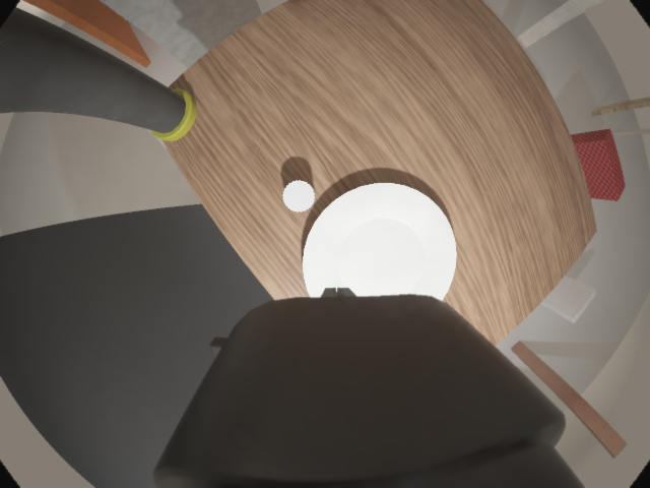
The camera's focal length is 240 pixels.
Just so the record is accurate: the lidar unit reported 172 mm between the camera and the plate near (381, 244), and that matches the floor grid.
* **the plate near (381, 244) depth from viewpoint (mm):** 172
